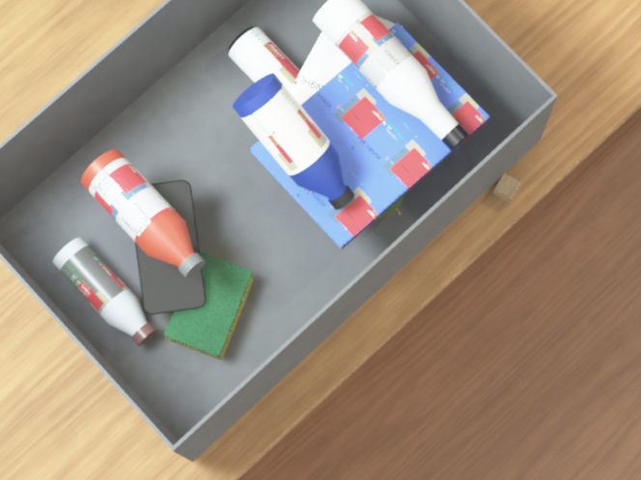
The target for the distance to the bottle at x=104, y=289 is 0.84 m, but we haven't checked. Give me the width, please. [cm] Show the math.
Depth ≈ 213.7 cm
Edge pixels: (92, 306), (120, 280)
Size in the image = √((120 − 92)² + (306 − 280)²) = 38 px
Focal length ≈ 1730 px
True size = depth × size in the image ÷ focal length = 213.7 × 38 ÷ 1730 = 4.7 cm
